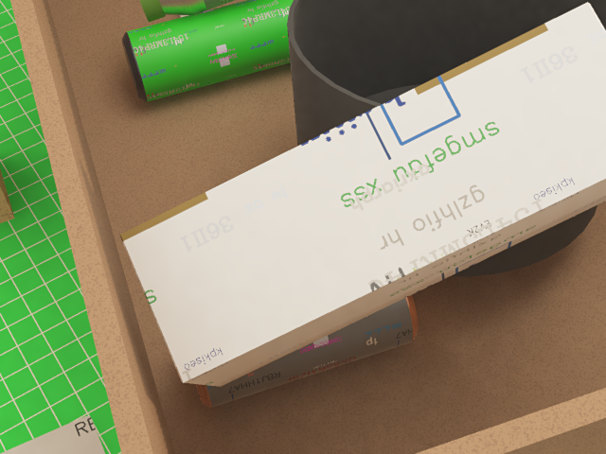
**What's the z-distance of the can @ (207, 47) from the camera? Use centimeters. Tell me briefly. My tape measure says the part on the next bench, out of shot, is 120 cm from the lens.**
71.7 cm.

